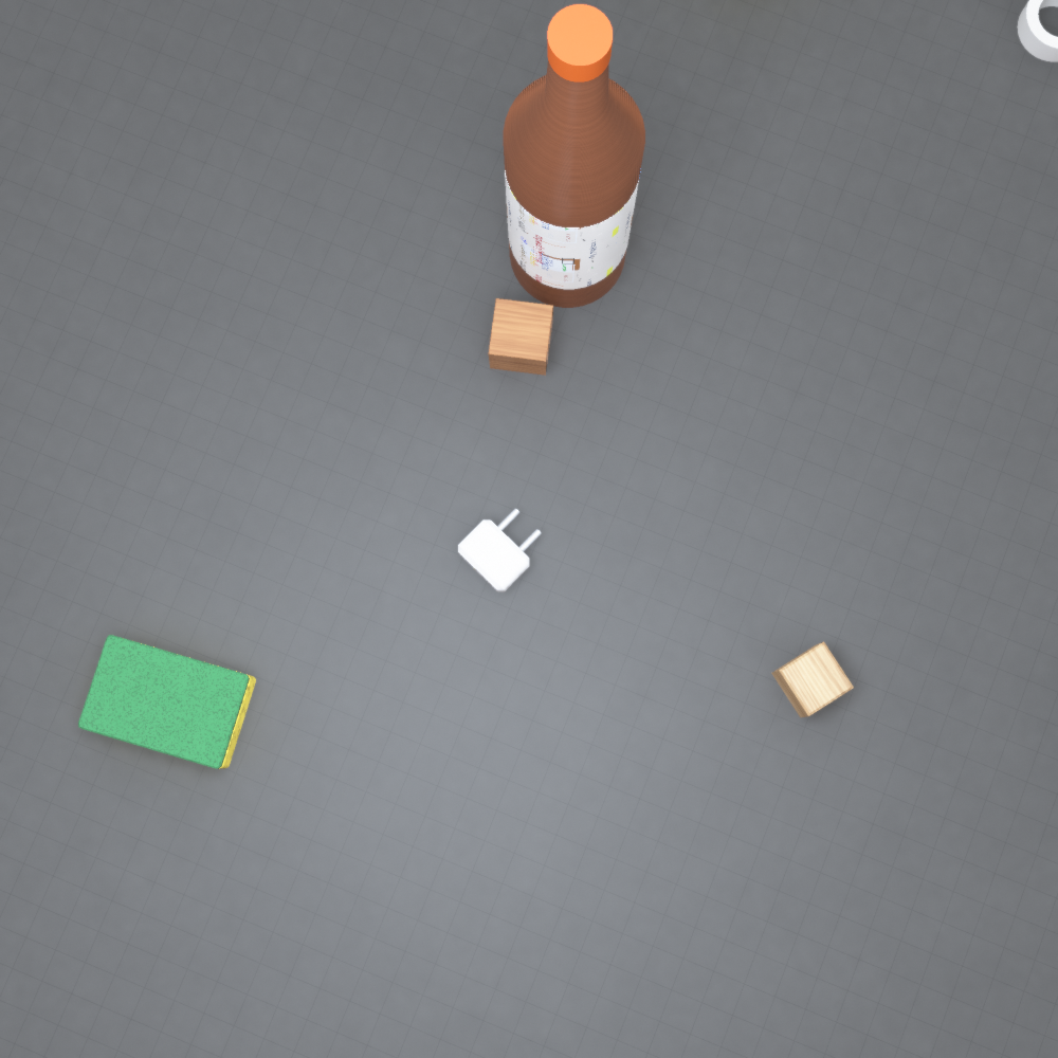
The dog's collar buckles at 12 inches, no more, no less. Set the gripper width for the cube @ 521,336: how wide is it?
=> about 1.5 inches
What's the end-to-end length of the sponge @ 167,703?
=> about 3.7 inches
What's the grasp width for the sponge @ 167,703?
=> about 2.3 inches
